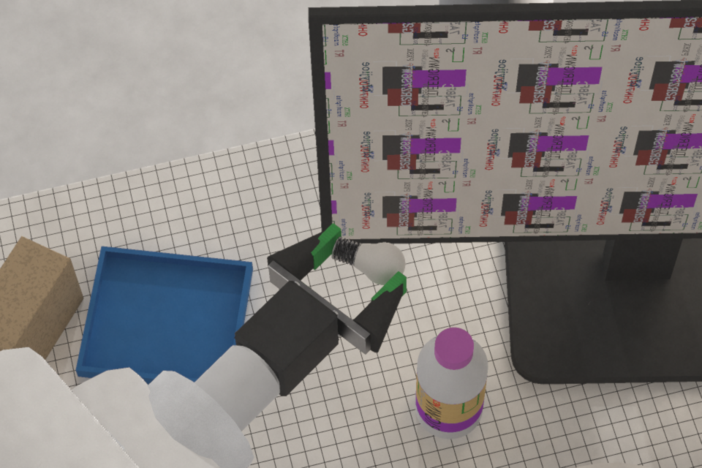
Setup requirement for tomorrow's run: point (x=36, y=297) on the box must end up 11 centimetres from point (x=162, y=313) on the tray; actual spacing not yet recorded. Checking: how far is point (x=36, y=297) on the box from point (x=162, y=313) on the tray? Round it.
~12 centimetres
